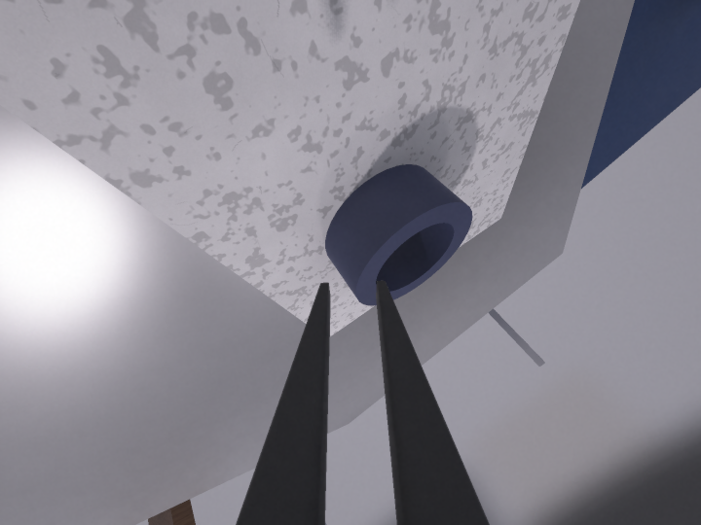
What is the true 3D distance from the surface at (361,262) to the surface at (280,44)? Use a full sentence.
Measured point to point, the surface at (361,262) and the surface at (280,44) are 4.9 inches apart.
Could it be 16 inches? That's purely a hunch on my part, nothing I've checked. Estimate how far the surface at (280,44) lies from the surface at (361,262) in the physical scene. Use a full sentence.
From the surface at (361,262) to the surface at (280,44) it is 4.9 inches.
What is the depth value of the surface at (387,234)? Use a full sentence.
The surface at (387,234) sits 7.5 inches from the camera.
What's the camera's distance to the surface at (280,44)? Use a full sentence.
In camera coordinates, the surface at (280,44) has a depth of 4.8 inches.
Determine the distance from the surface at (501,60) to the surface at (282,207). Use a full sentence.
The vector from the surface at (501,60) to the surface at (282,207) has a length of 6.9 inches.
